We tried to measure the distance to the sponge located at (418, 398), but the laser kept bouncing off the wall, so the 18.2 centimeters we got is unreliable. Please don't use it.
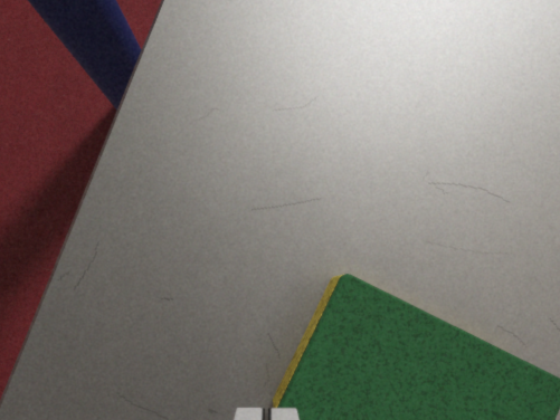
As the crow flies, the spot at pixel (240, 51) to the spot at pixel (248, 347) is 14 centimeters.
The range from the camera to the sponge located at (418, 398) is 21.6 centimeters.
